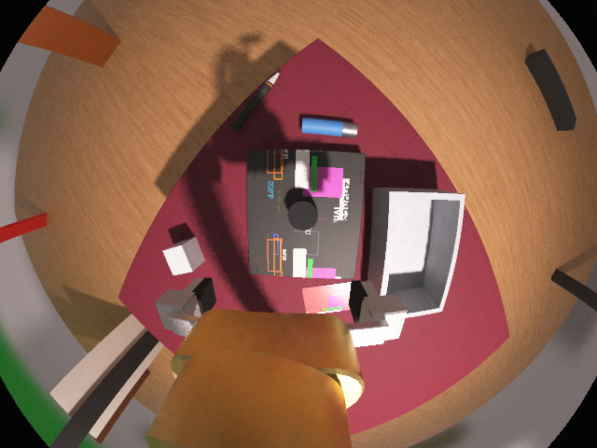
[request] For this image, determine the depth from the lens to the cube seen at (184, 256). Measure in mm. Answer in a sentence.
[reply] The camera is separated from the cube seen at (184, 256) by 269 millimeters.
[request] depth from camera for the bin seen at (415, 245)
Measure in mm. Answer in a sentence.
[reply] Relative to the camera, the bin seen at (415, 245) sits at a depth of 283 millimeters.
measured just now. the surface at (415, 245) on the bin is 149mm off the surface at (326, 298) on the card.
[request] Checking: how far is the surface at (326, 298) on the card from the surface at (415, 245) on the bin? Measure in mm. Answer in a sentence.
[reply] The direct distance between the surface at (326, 298) on the card and the surface at (415, 245) on the bin works out to 149 millimeters.
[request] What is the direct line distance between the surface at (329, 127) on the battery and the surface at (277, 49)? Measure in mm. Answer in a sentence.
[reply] Going straight from the surface at (329, 127) on the battery to the surface at (277, 49) covers 842 millimeters.
